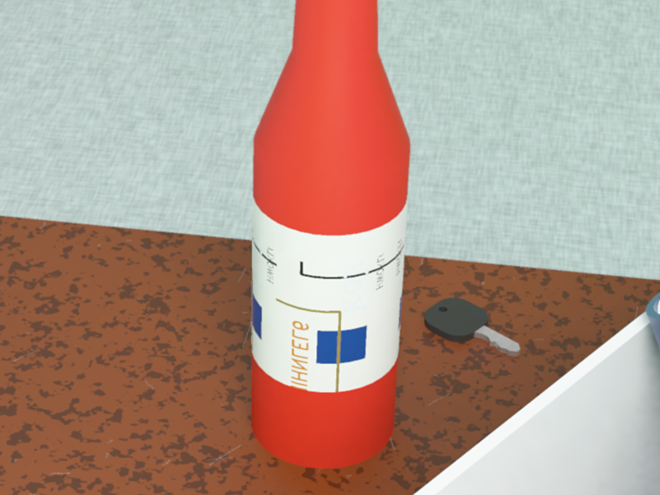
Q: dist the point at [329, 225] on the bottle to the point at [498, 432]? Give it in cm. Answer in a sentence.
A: From the point at [329, 225] on the bottle to the point at [498, 432] it is 13.1 centimetres.
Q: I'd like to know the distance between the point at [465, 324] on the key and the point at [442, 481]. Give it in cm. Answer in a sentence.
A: Going straight from the point at [465, 324] on the key to the point at [442, 481] covers 26.6 centimetres.
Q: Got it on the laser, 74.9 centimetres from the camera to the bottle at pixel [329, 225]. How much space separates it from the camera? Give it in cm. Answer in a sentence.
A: The bottle at pixel [329, 225] has a depth from the camera of 74.9 centimetres.
